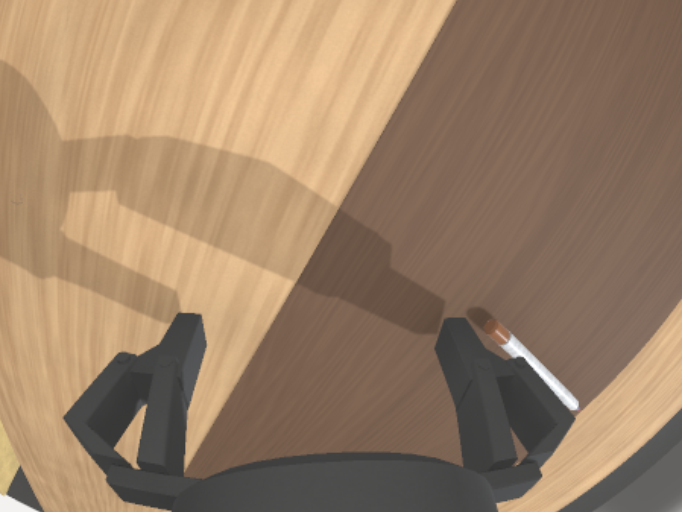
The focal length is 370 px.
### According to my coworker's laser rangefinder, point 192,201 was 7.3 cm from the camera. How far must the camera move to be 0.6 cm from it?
6.7 cm

